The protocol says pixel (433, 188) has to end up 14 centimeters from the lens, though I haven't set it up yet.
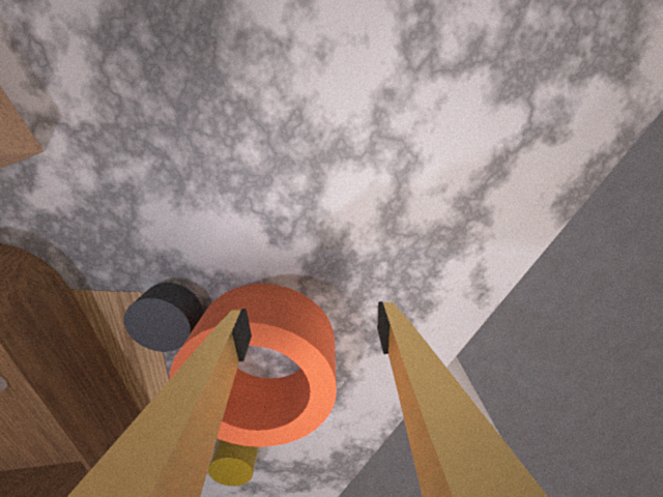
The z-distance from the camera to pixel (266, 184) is 19 centimeters.
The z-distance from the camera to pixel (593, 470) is 170 centimeters.
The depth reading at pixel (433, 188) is 20 centimeters.
